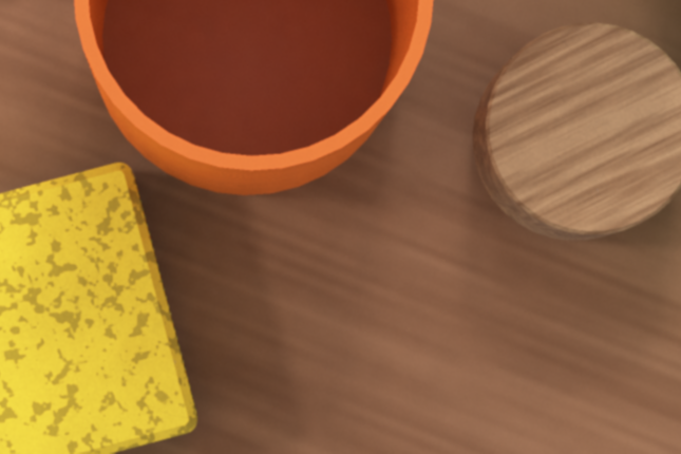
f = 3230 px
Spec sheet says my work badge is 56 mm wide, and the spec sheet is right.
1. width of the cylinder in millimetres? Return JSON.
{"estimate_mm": 54}
